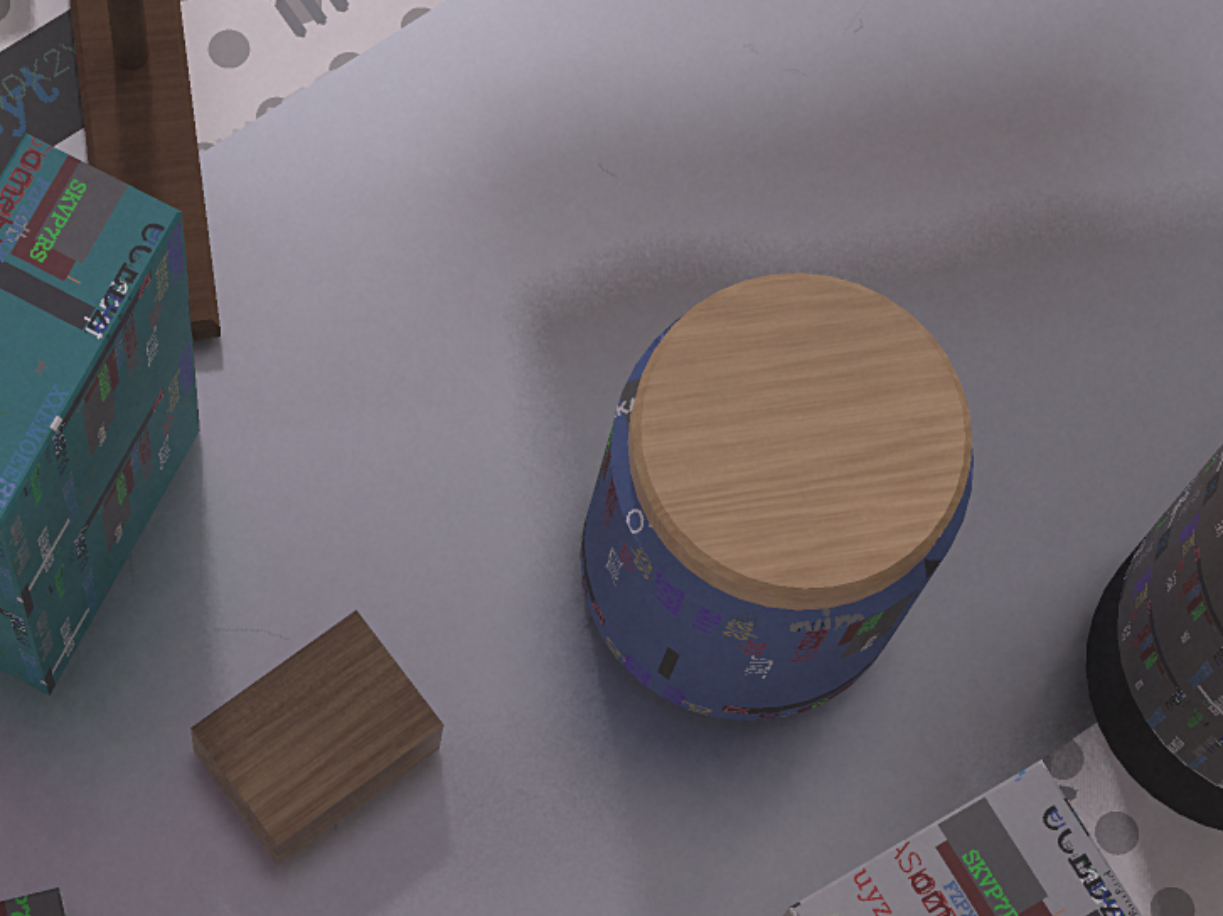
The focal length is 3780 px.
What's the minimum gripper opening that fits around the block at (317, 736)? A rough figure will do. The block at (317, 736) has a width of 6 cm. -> 6 cm
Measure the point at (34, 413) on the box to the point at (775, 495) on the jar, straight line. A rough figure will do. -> 19 cm
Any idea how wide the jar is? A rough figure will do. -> 9 cm
